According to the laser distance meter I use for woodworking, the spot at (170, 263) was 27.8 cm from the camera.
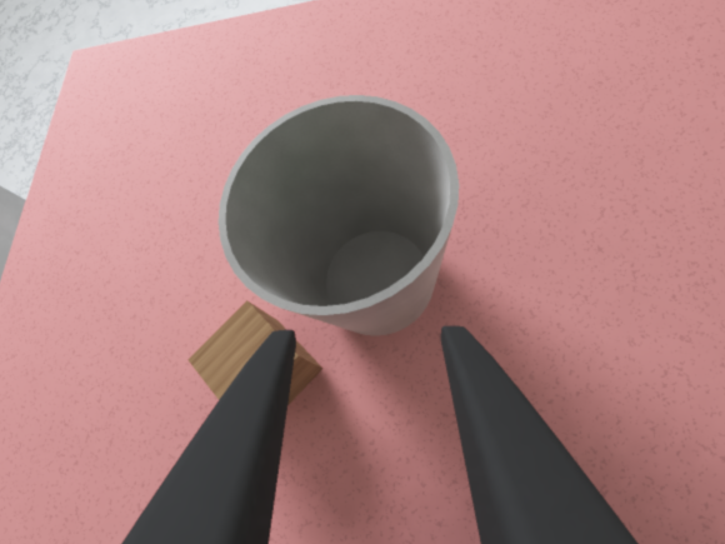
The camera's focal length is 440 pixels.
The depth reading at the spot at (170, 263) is 27.8 cm.
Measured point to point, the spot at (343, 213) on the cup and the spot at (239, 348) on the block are 8.7 cm apart.
